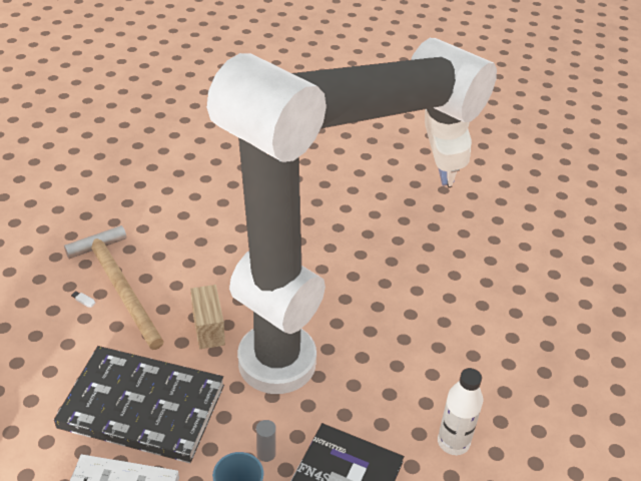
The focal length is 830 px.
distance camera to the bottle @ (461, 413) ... 117 centimeters
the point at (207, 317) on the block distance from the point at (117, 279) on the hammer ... 21 centimeters
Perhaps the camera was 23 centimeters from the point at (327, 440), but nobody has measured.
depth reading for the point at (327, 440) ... 123 centimeters
